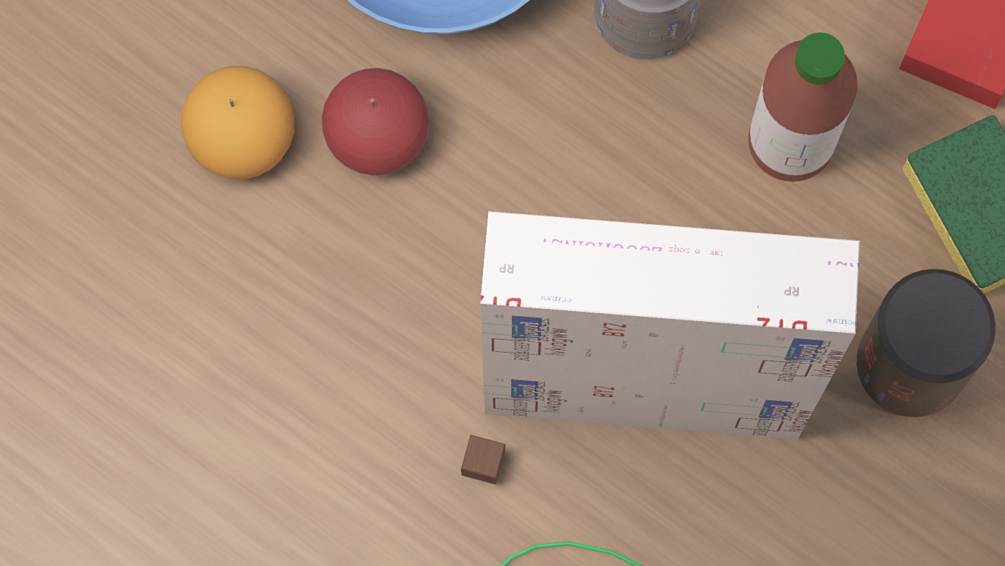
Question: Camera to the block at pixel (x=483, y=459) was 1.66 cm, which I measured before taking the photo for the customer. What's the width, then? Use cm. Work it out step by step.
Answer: 1.66 cm can't be right, so I'll go by the picture.
Distance ≈ 165.7 cm
Edge pixels: (464, 454), (501, 464)
Apparent size = √((501 − 464)² + (464 − 454)²) = 38 px
Focal length ≈ 2530 px
Real size = distance × apparent size / focal length = 165.7 × 38 / 2530 = 2.5 cm
